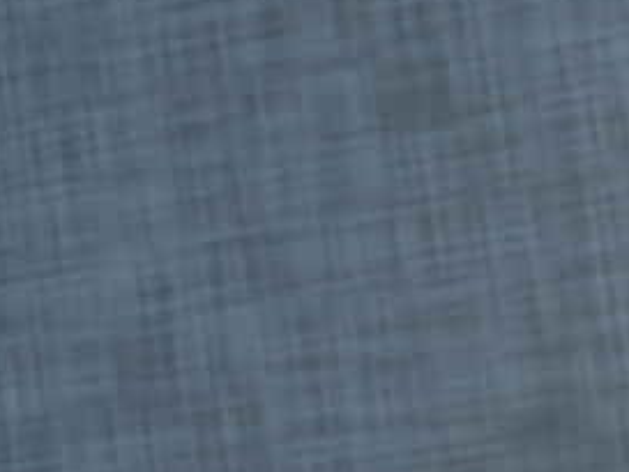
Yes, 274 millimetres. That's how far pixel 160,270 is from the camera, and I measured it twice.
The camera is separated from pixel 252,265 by 269 millimetres.
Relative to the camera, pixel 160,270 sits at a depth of 274 millimetres.
